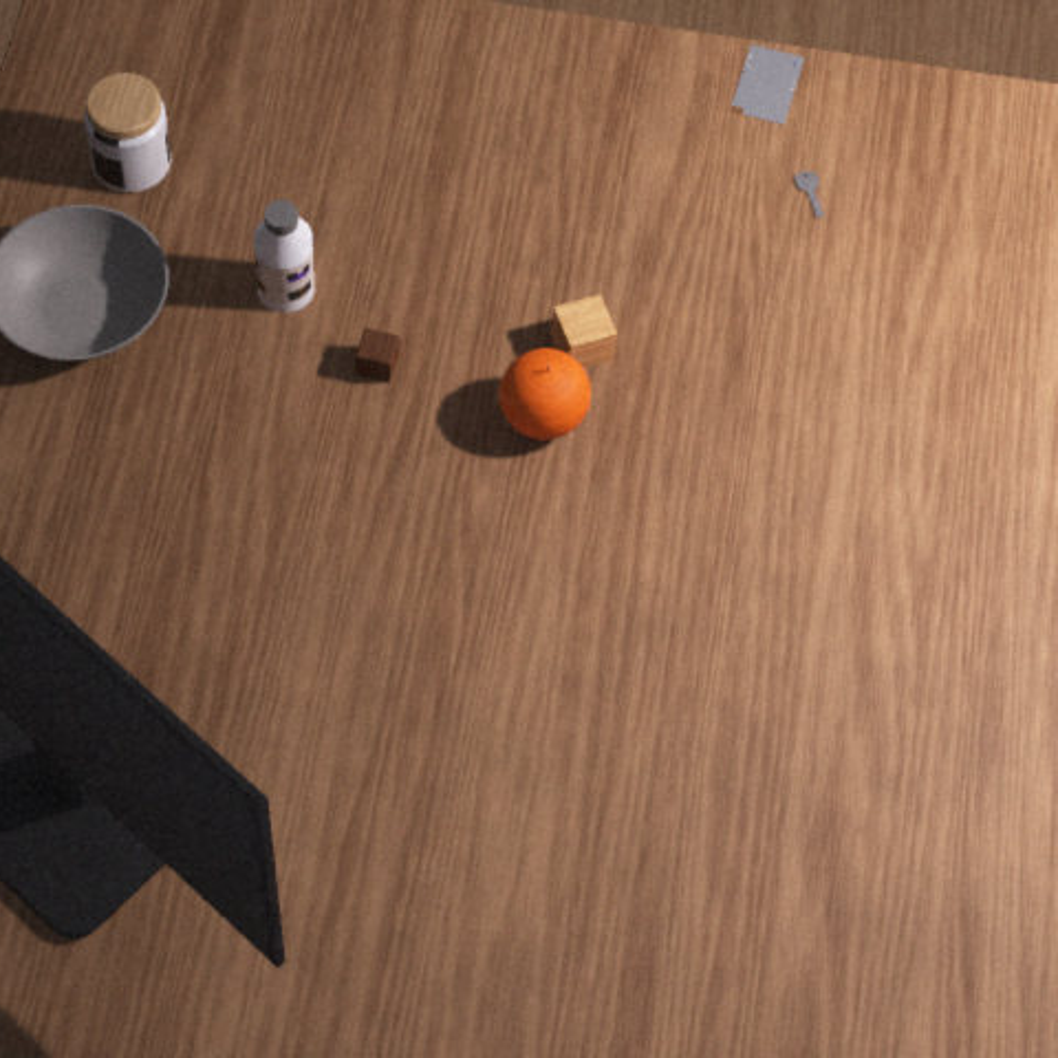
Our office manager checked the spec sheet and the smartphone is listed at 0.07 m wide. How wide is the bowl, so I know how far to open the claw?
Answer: 0.16 m
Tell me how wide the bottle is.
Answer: 0.05 m
